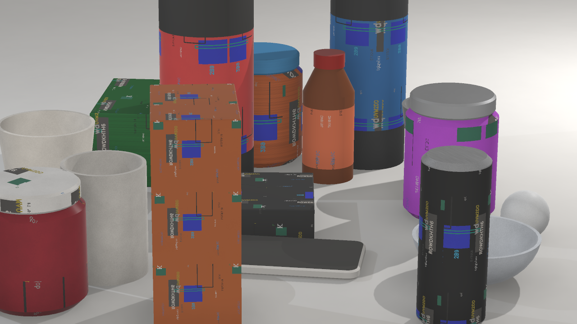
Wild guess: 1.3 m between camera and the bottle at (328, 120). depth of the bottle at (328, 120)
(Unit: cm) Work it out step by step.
Physical span ≈ 13.0 cm
Endpoints: (327, 184), (329, 48)
Span in the image = √((329 - 327)² + (184 - 48)²) = 136 px
Focal length ≈ 1660 px
Depth = focal length · physical span / span in the image = 1660 · 13.0 / 136 = 158.7 cm
